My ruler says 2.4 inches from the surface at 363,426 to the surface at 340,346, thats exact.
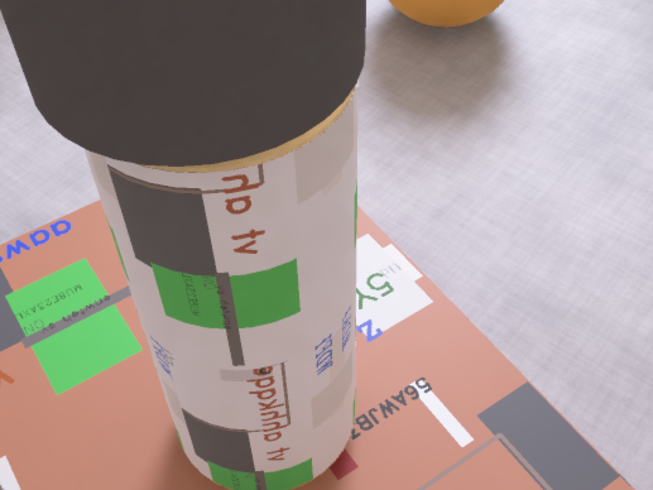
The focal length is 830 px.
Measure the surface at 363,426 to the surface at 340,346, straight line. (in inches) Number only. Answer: 2.4
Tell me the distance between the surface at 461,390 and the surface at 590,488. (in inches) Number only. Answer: 1.8
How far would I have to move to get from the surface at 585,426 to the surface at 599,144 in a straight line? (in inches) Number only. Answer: 5.7
